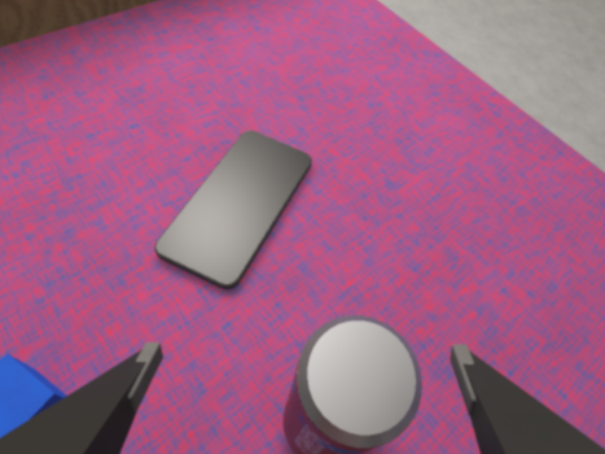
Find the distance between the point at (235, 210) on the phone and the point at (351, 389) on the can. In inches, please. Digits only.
8.6
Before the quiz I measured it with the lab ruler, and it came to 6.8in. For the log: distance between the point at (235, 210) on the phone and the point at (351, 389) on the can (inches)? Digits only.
6.8
